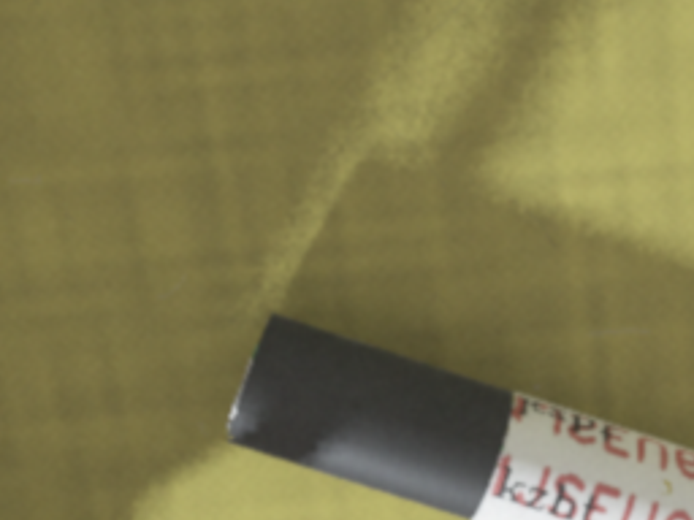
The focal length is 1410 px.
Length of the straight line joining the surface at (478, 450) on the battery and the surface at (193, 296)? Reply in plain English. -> Measured point to point, the surface at (478, 450) on the battery and the surface at (193, 296) are 4.6 centimetres apart.
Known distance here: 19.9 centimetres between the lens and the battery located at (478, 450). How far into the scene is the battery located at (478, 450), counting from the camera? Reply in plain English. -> In camera coordinates, the battery located at (478, 450) has a depth of 19.9 centimetres.
